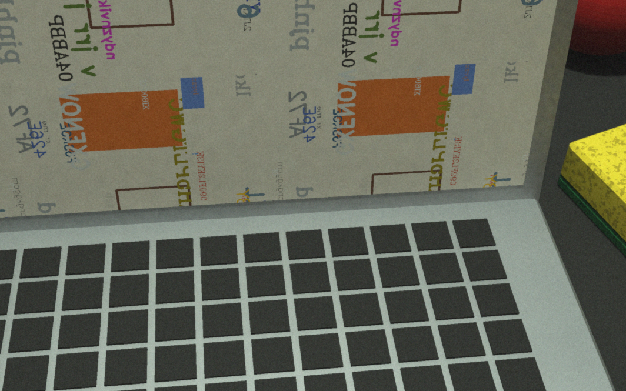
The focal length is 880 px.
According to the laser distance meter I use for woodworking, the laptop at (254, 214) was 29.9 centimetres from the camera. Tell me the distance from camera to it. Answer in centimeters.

29.9 cm

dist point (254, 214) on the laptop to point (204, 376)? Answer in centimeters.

6.6 cm

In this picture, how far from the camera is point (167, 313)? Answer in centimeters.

26.9 cm

